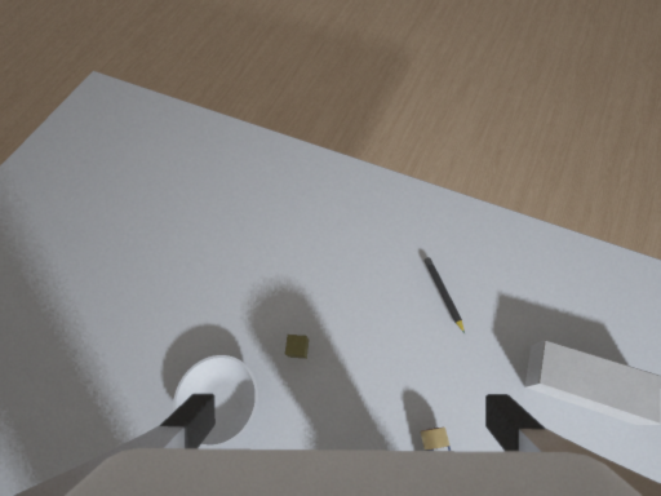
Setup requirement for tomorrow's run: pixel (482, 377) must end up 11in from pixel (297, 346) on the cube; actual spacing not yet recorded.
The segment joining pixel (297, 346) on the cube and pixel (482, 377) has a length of 8in.
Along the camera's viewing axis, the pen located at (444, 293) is 18in out.
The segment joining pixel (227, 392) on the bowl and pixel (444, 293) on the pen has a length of 11in.
